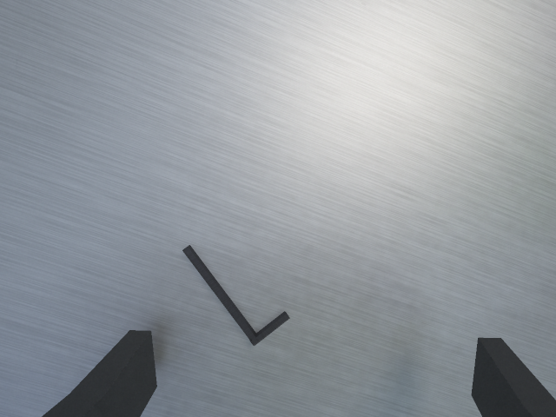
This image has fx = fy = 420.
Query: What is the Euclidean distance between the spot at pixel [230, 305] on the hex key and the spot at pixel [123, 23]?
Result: 4.1 in
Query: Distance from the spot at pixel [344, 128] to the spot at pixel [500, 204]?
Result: 2.7 in
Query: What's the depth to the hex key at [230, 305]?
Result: 5.8 in
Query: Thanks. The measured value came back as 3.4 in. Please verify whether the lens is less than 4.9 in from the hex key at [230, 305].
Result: Yes
